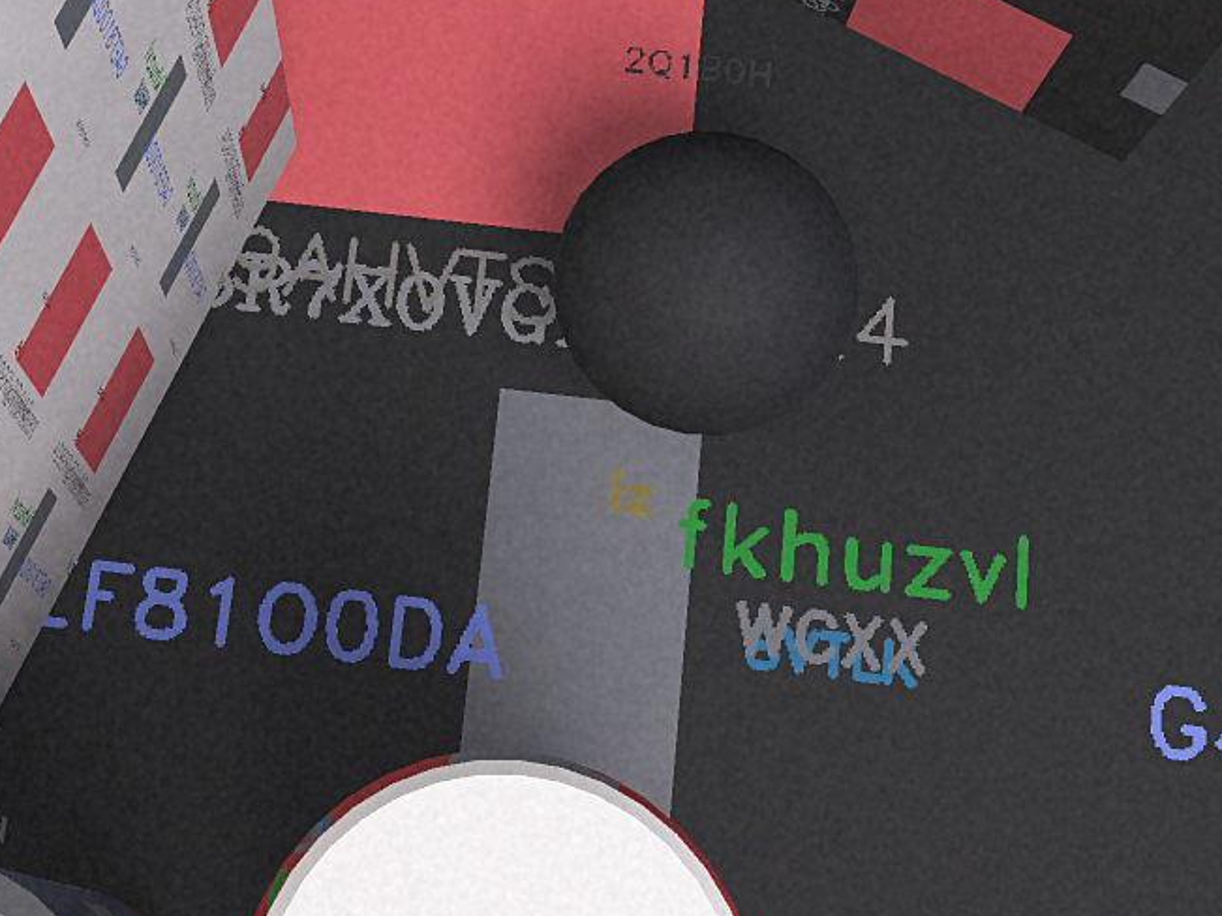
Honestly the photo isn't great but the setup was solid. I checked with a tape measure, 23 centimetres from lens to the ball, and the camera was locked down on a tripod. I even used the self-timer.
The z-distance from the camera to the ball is 23 centimetres.
